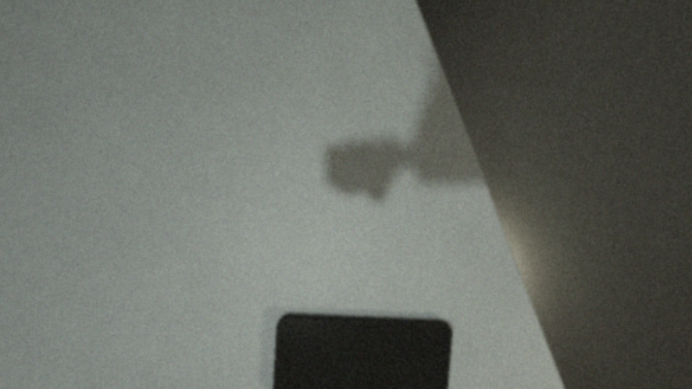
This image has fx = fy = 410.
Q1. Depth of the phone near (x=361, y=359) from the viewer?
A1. 36.2cm, roughly.

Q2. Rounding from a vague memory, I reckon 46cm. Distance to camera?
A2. 36.2cm.

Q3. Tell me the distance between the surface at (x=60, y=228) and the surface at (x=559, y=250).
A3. roughly 125.5cm

